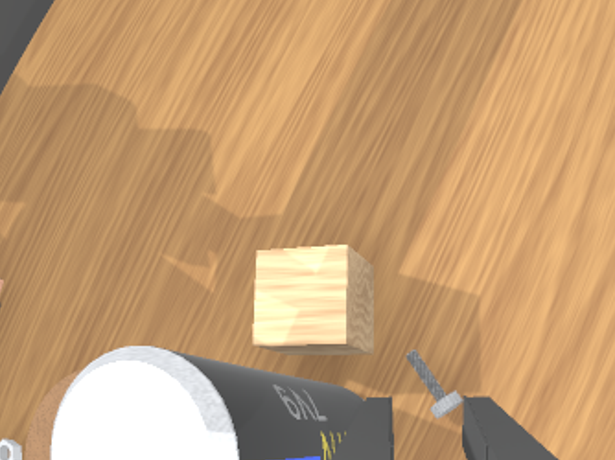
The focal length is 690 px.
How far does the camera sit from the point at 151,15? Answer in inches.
14.4 inches.

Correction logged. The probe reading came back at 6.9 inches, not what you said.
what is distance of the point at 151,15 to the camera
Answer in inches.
6.9 inches.

